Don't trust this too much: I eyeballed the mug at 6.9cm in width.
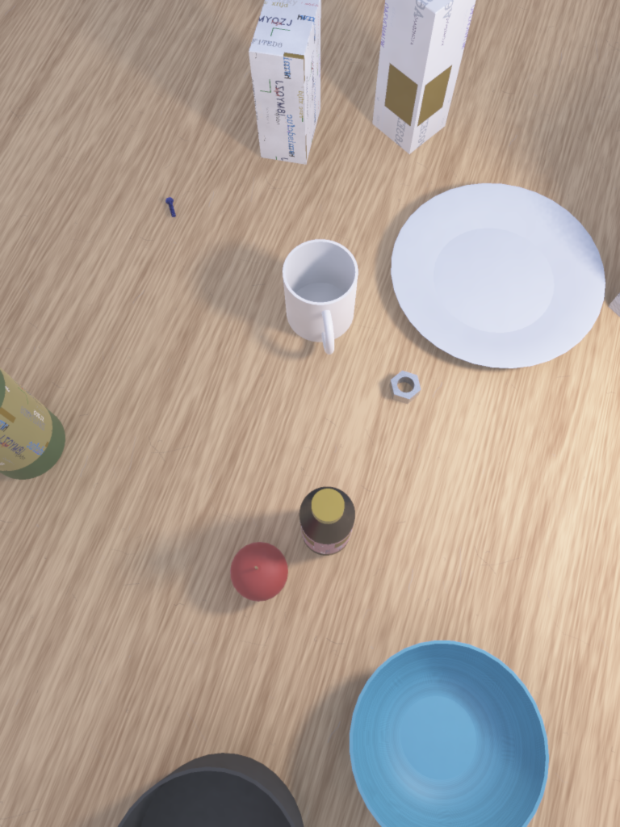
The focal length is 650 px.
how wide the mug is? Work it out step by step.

Distance from the camera ≈ 73.1 cm
Endpoints: (284, 292), (355, 299)
Size in pixels = √((355 − 284)² + (299 − 292)²) = 71 px
Physical size = distance from the camera × size in pixels / focal length = 73.1 × 71 / 650 = 8.0 cm
